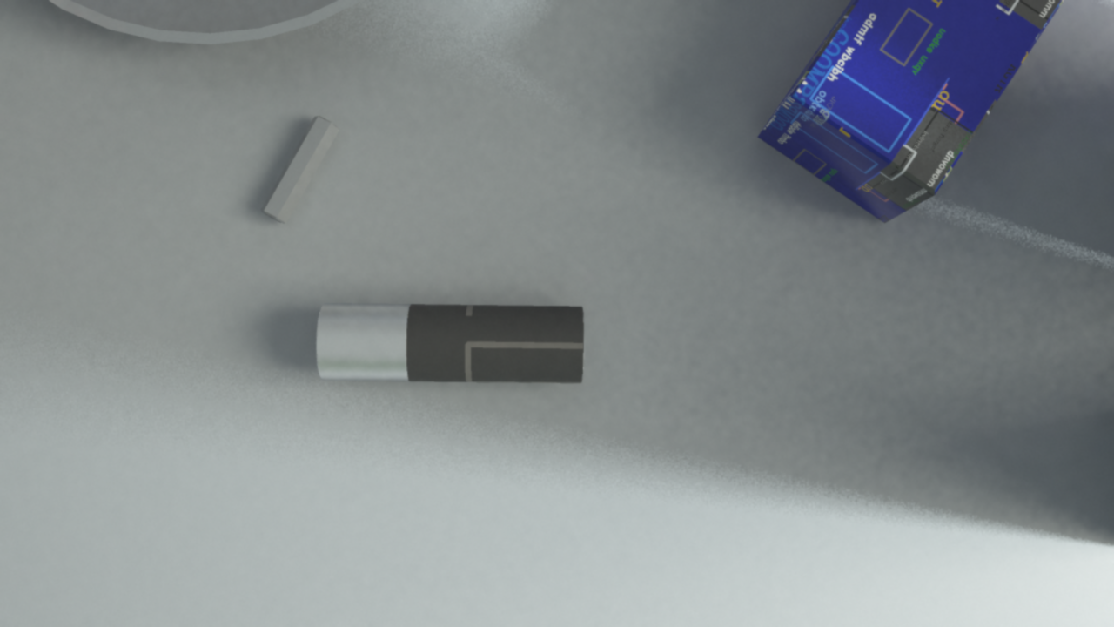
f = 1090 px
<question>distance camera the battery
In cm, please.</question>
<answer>28.3</answer>
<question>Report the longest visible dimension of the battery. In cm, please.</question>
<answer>7</answer>
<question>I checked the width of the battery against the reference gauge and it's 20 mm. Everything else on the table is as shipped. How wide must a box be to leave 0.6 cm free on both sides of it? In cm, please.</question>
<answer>3.2</answer>
